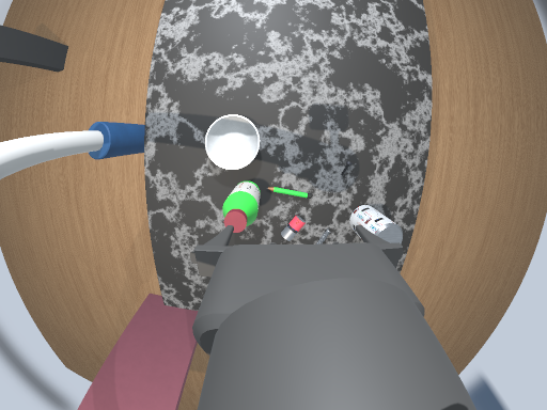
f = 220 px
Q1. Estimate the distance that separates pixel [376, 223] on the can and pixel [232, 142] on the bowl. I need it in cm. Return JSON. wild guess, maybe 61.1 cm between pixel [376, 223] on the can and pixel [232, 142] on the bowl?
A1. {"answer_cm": 30.6}

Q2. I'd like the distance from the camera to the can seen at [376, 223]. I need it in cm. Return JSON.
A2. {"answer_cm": 35.5}

